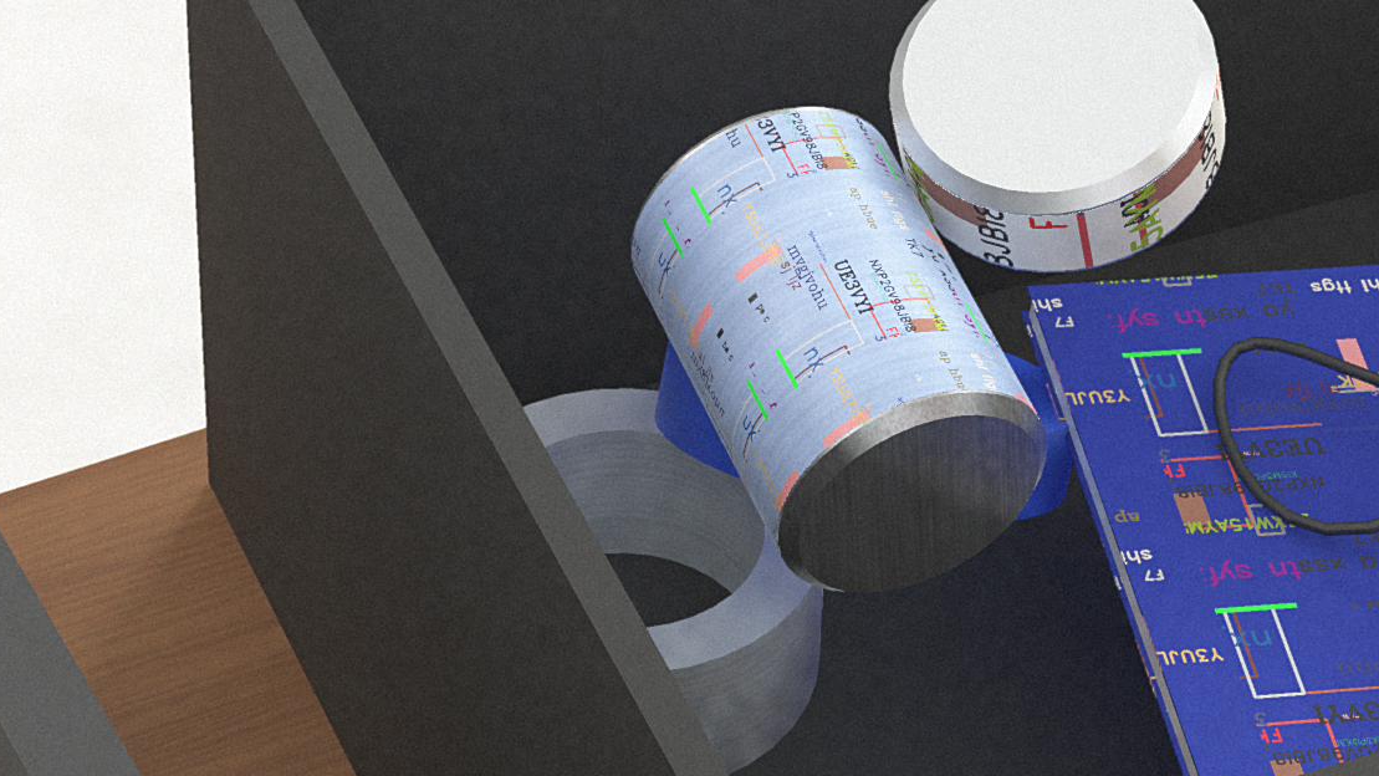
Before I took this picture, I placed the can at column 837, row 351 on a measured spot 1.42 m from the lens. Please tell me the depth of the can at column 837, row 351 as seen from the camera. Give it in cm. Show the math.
Distance = 142.0 cm (given)
There's nothing to calculate: the depth is 142.0 cm.
